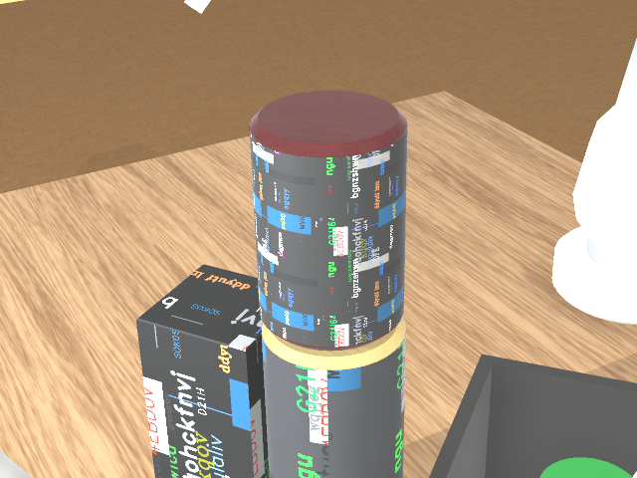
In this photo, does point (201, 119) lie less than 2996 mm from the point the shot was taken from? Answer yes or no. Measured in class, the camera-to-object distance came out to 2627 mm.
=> Yes
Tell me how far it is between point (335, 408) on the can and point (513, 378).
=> 142 mm
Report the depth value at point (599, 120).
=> 733 mm
